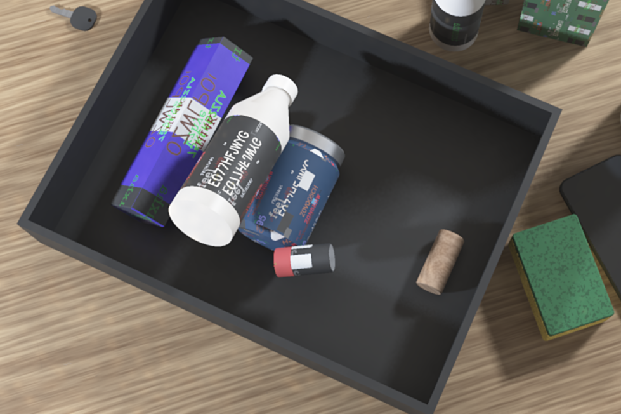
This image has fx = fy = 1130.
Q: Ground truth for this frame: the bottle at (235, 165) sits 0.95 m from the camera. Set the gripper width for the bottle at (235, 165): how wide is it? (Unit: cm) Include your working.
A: Depth = 95.0 cm, as given
Opposite edges: (210, 140), (268, 174)
Size in the image = sqrt((268 - 210)^2 + (174 - 140)^2) = 67 px
Actual size = depth * size in the image / focal length = 95.0 * 67 / 1130 = 5.6 cm
